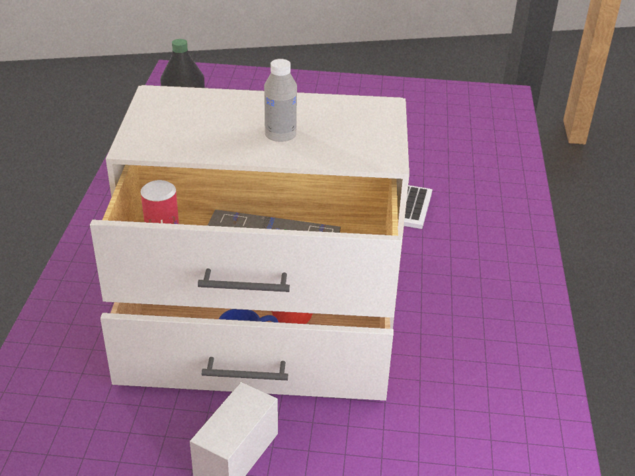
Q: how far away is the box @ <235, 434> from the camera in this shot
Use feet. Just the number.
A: 4.1
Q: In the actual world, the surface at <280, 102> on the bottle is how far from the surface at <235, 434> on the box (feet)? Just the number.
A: 1.7
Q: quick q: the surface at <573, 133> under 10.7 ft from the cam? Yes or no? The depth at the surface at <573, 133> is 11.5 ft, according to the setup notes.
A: No
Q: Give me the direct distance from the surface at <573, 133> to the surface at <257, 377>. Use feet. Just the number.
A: 8
